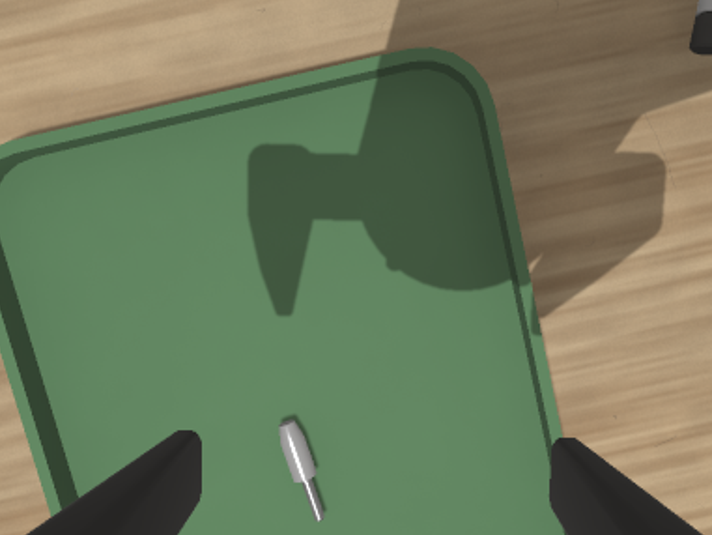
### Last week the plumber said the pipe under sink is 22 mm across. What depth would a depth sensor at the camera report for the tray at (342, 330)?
245 mm

